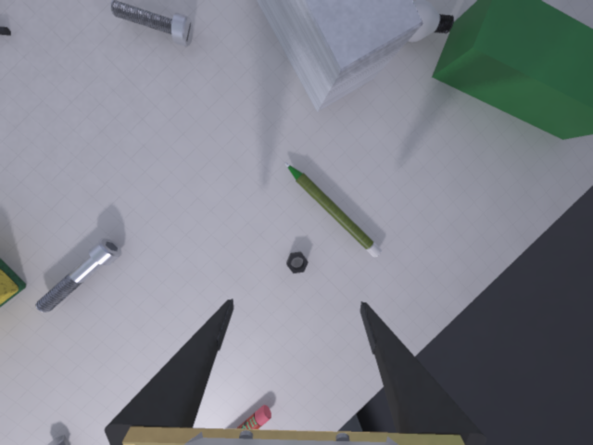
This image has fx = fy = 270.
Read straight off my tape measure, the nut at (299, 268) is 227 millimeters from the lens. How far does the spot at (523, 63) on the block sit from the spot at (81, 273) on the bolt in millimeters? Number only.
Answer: 352
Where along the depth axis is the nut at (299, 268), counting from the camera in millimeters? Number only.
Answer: 227
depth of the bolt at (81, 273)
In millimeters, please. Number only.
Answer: 201
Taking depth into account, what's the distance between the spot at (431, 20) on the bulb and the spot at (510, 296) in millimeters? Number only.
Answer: 404
